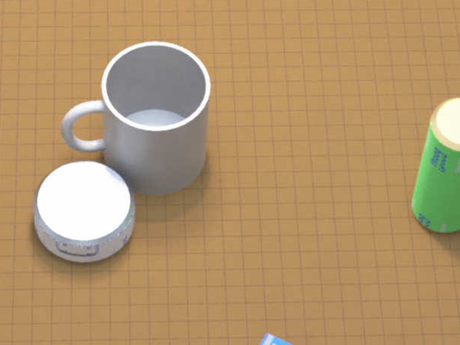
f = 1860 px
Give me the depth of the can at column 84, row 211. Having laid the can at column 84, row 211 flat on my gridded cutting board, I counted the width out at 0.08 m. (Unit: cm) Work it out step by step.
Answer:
True size = 8.0 cm (as stated)
Edge pixels: (34, 211), (133, 211)
Apparent size = 133 - 34 = 99 px
Distance from the camera = focal length * true size / apparent size = 1860 * 8.0 / 99 = 150.3 cm
